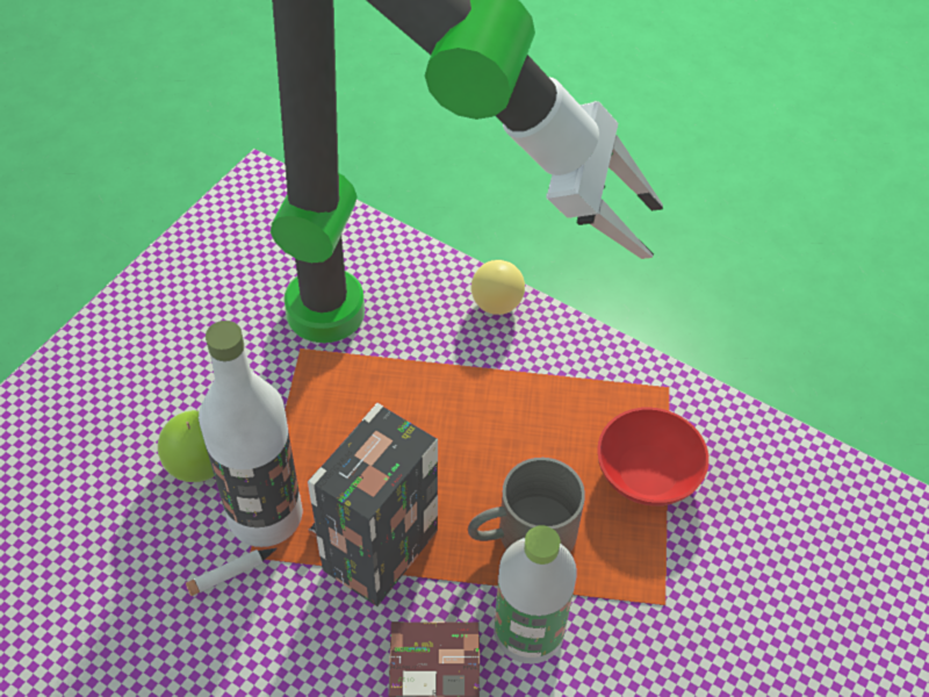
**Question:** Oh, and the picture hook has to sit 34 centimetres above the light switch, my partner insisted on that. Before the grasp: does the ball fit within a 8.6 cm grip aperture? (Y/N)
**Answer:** Y.

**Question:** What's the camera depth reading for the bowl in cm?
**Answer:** 128.5 cm.

